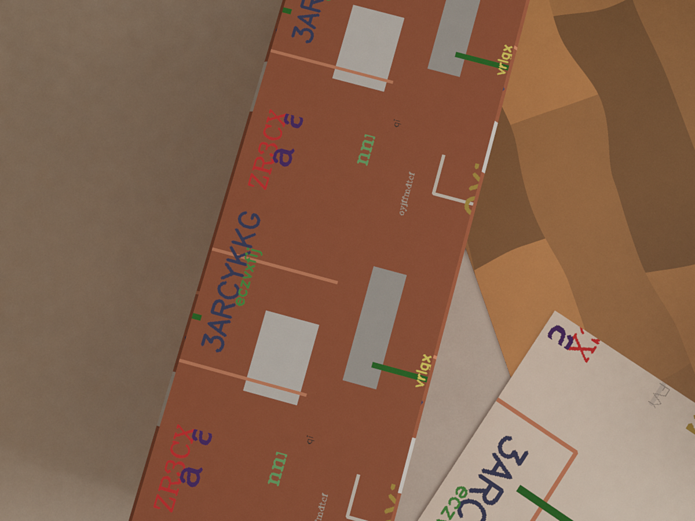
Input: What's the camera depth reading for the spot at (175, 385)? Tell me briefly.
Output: Seen from the camera, the spot at (175, 385) lies at a depth of 0.232 meters.
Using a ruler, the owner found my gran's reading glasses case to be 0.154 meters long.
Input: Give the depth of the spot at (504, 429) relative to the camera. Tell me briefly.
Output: Along the camera's viewing axis, the spot at (504, 429) is 0.387 meters out.
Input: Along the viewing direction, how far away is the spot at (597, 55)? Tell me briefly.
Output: Relative to the camera, the spot at (597, 55) sits at a depth of 0.408 meters.
